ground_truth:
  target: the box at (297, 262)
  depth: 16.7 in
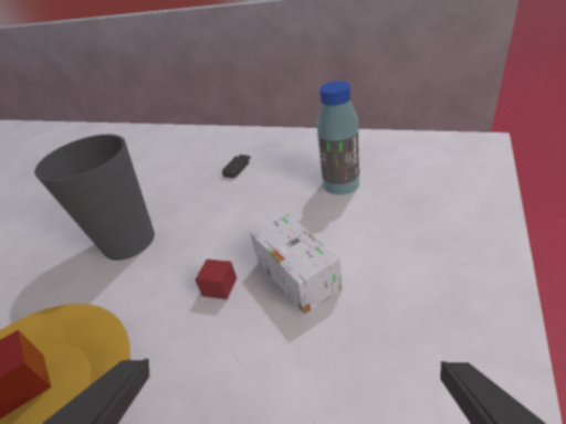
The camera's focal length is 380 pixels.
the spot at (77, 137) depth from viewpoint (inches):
36.7
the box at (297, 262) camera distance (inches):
16.7
